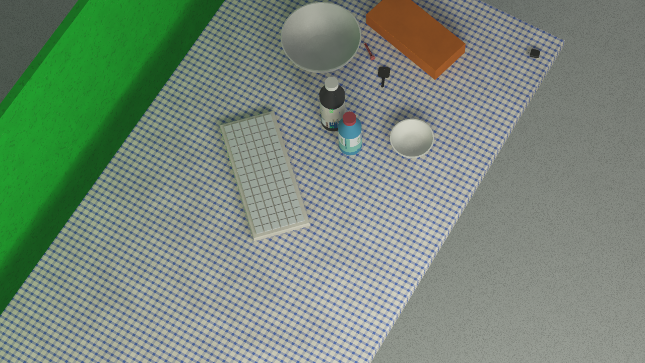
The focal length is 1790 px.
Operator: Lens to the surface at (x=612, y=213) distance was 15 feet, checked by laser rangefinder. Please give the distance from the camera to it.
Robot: 15 feet
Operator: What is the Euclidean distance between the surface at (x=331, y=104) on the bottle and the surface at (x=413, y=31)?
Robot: ~1 foot
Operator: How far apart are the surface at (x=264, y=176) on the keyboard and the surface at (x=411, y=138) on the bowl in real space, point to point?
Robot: ~1.1 feet
